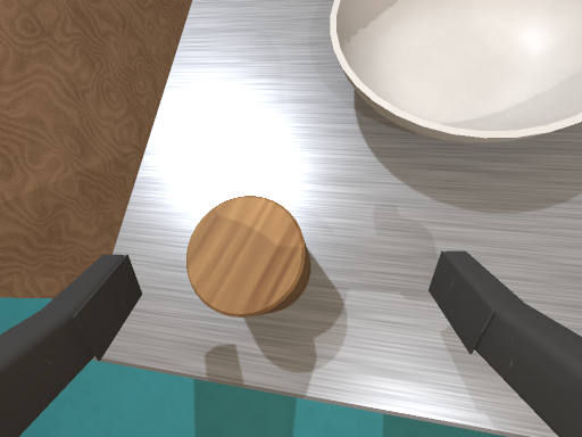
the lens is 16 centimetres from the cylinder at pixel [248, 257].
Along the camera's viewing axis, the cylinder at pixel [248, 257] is 16 centimetres out.
